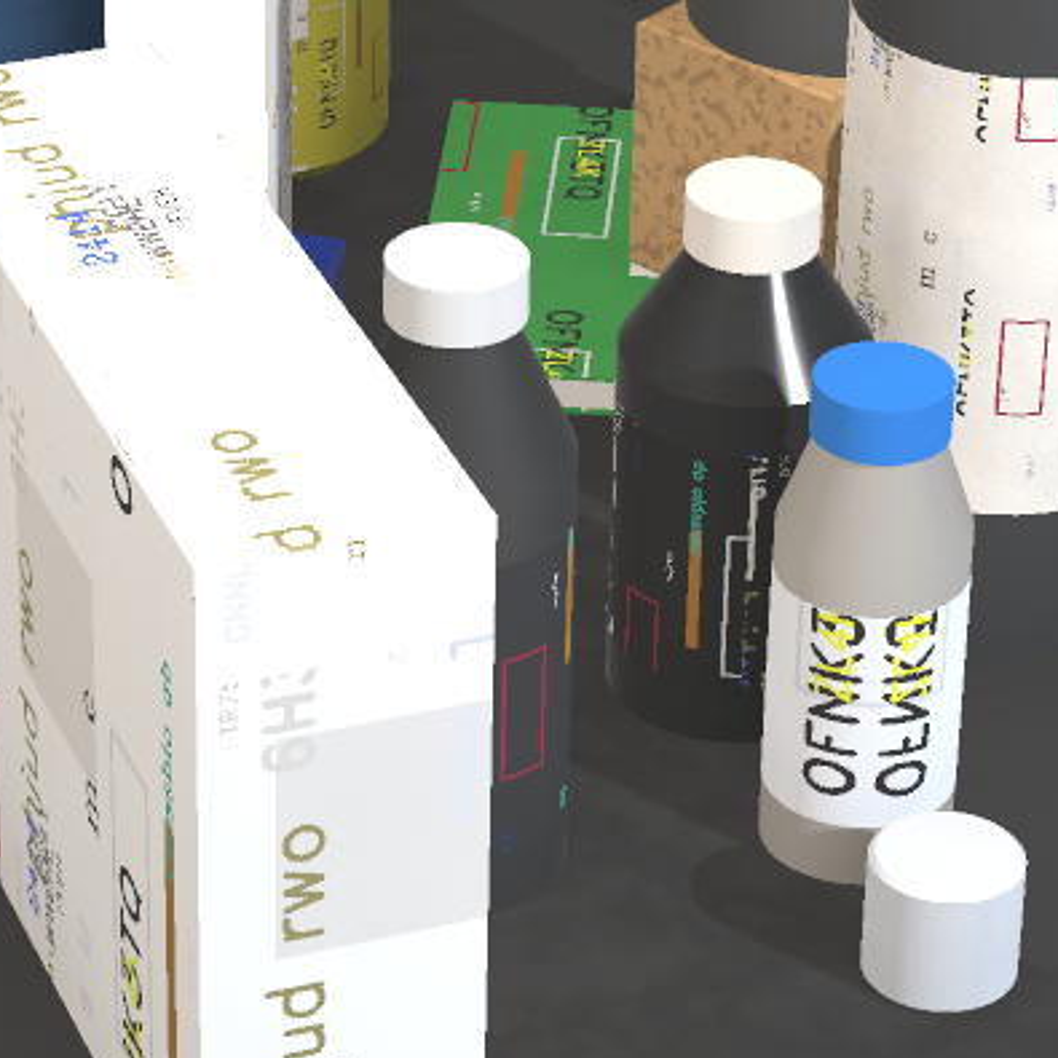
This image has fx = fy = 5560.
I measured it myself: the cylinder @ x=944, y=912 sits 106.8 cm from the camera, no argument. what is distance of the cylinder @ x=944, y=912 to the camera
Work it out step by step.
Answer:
Distance from the camera = 106.8 cm (as stated)
There's nothing to calculate: the depth is 106.8 cm.
